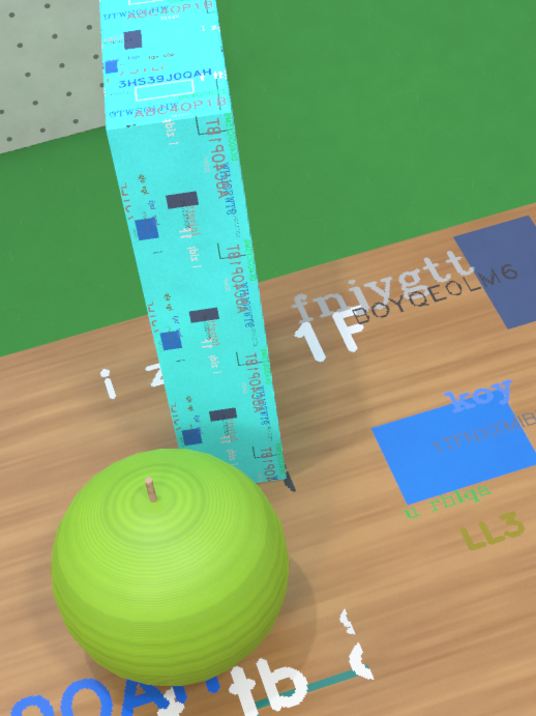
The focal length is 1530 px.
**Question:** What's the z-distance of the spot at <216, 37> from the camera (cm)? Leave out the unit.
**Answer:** 49.4

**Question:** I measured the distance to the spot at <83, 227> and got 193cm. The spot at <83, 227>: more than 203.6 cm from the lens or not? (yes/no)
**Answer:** No

